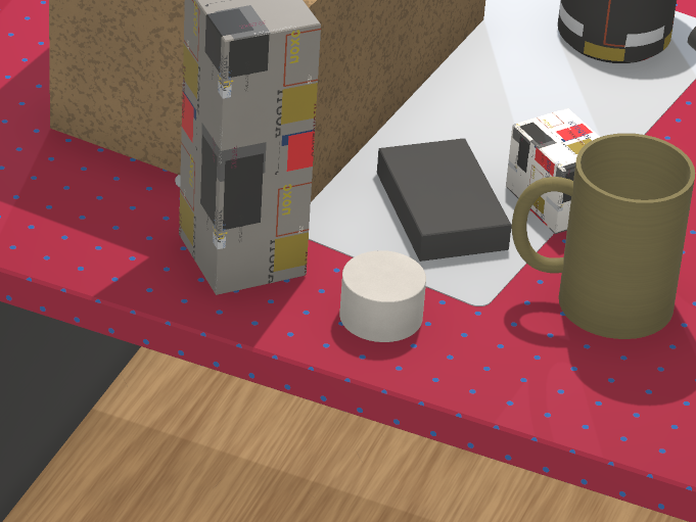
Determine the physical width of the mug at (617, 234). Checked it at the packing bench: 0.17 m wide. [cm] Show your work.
True size = 17.0 cm, as given
No estimate is needed, so the answer is 17.0 cm.
